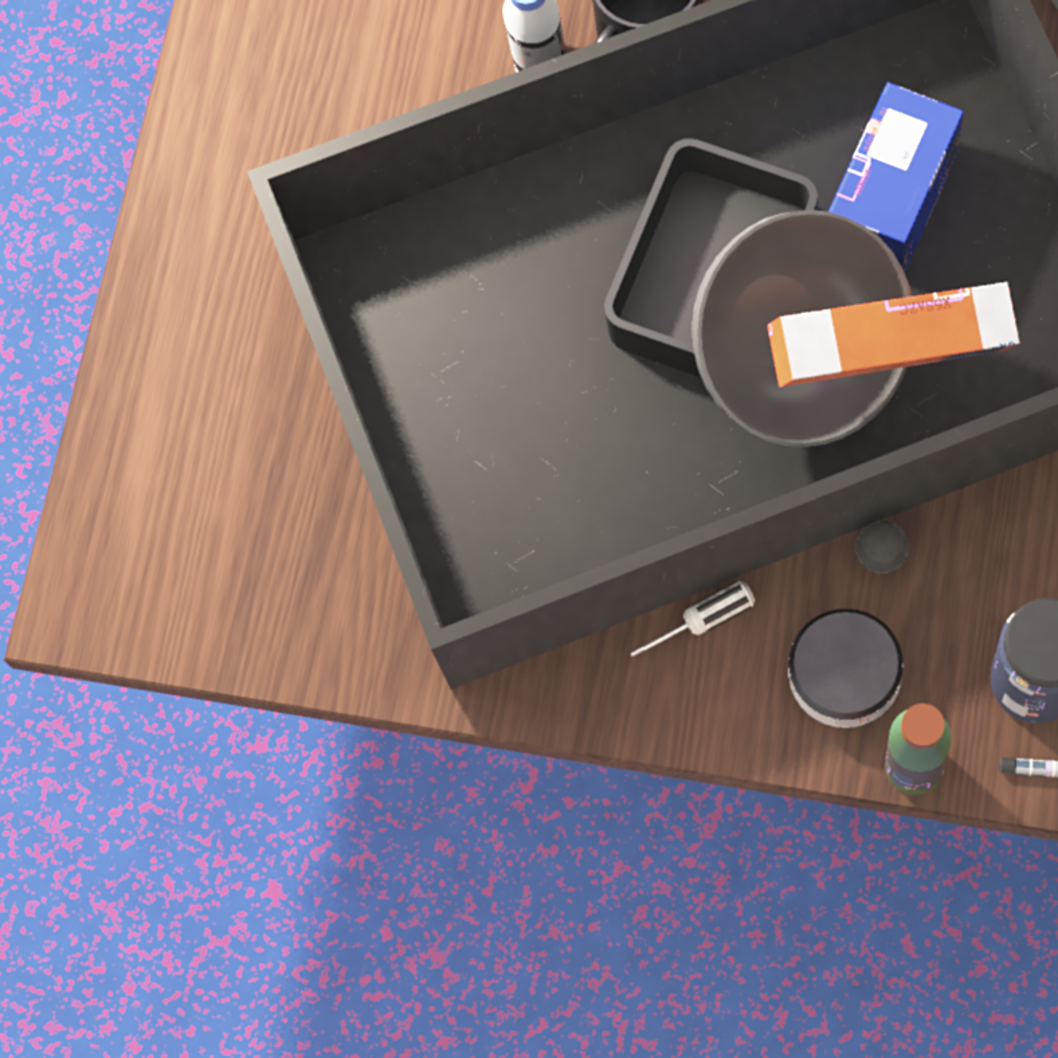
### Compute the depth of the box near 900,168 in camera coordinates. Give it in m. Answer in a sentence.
It's about 2.13 m away.

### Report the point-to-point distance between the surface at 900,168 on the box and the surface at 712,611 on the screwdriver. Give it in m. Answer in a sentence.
The distance is about 0.37 m.

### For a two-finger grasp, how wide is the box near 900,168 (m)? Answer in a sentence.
I'd say 0.07 m.

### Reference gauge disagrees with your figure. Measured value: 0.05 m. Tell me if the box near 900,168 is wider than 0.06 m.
No

